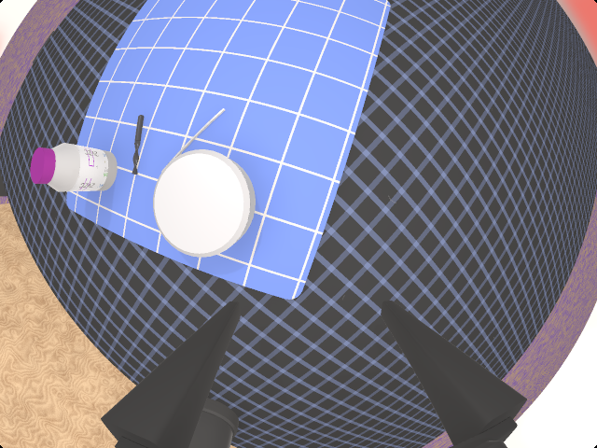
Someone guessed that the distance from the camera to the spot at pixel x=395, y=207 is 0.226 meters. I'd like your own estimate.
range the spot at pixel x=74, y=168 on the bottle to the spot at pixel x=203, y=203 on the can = 0.13 meters
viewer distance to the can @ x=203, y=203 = 0.163 meters
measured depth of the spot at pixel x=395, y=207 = 0.206 meters
